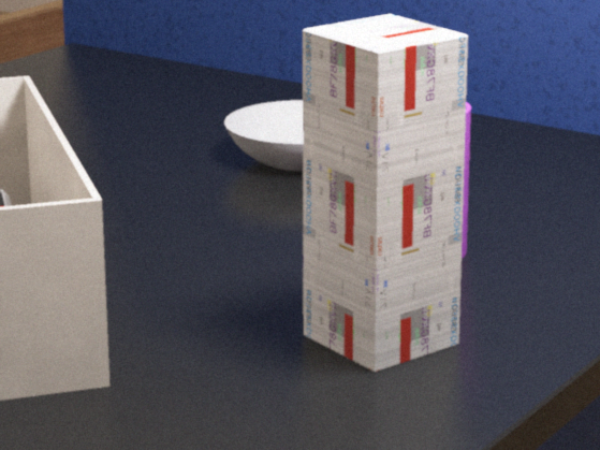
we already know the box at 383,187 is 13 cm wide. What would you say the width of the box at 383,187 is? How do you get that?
Real size ≈ 13.0 cm (from the question)
So the width is 13.0 cm.
